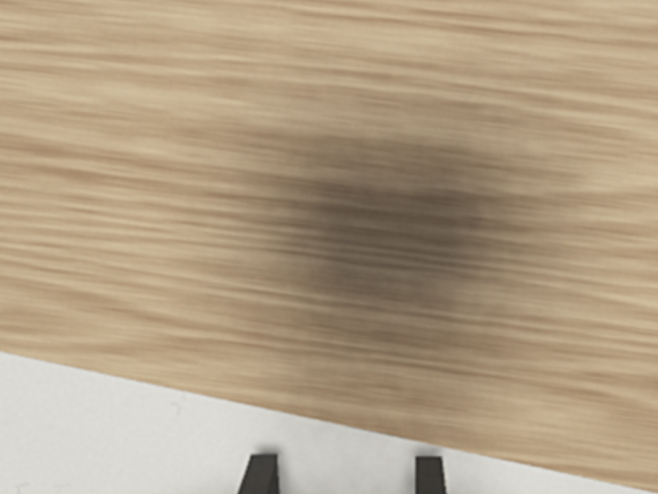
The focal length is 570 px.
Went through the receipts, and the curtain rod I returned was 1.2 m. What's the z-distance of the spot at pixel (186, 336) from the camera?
0.127 m
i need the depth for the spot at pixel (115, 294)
0.125 m
